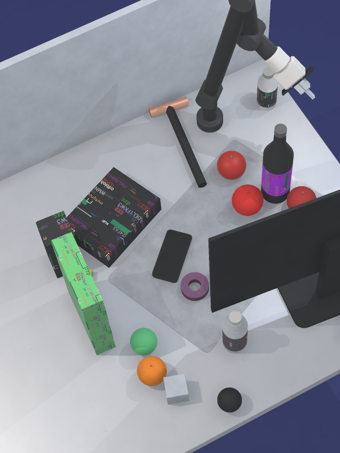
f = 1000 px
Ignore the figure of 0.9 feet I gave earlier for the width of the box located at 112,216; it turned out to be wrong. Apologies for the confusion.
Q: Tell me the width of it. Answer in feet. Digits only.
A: 0.7
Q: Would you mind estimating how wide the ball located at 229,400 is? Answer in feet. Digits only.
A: 0.2
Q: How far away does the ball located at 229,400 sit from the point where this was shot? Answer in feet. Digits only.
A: 7.7
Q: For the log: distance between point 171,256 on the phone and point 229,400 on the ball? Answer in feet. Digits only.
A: 1.4
